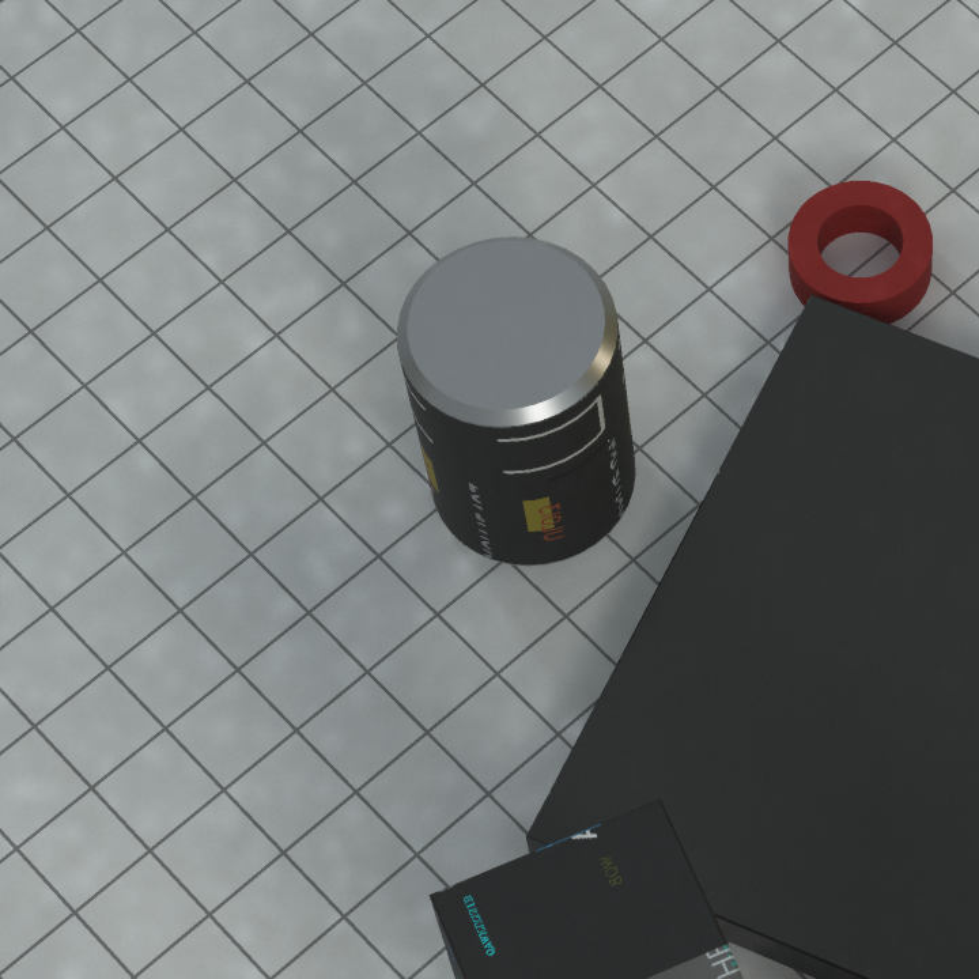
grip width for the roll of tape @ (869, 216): 5.5 centimetres
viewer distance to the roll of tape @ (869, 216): 123.5 centimetres
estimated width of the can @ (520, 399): 7.2 centimetres
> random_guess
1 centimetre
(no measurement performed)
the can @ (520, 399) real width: 7.2 centimetres
